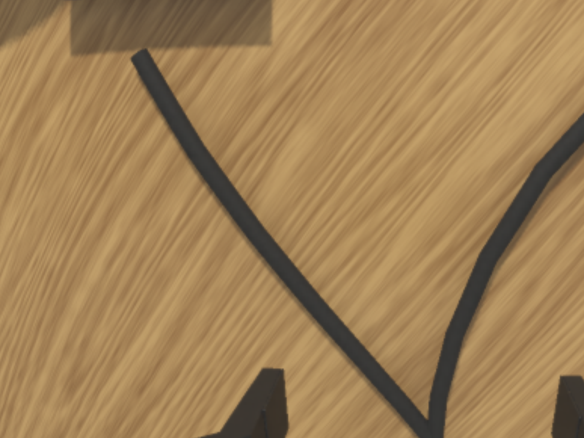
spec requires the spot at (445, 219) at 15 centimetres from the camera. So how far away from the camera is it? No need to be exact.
18 centimetres from the camera.
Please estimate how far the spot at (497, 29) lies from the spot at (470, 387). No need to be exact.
Somewhere around 13 centimetres.
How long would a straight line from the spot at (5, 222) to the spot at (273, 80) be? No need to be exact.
Roughly 13 centimetres.
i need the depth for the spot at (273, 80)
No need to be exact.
Approximately 18 centimetres.
